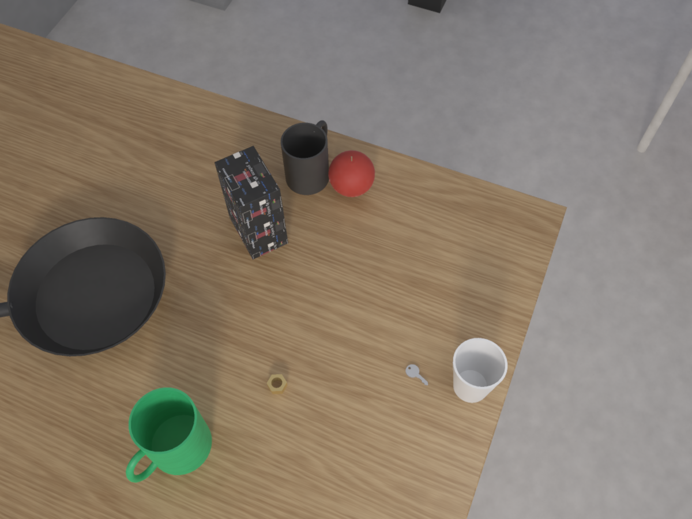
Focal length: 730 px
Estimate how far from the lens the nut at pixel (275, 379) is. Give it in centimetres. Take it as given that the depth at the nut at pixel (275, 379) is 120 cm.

120 cm

